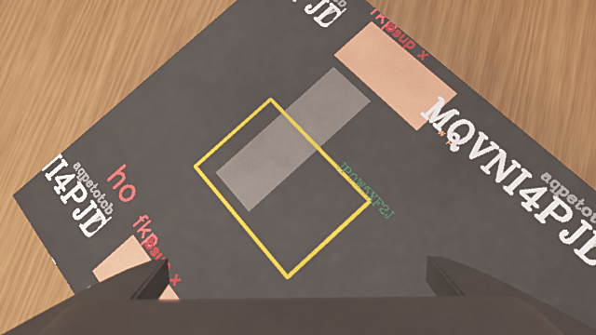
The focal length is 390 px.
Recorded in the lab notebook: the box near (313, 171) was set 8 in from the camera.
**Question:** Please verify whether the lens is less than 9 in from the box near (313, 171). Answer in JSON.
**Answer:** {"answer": true}

